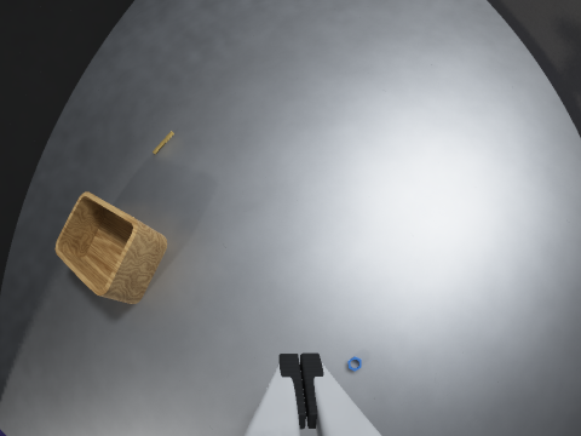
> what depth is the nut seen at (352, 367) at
about 19.9cm
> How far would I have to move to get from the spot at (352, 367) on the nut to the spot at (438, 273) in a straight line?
about 9.7cm
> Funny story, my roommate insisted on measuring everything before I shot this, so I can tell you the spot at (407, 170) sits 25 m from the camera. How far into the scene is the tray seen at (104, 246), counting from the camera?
about 29.5cm
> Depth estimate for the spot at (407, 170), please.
25 m can't be right. It looks like about 25cm.
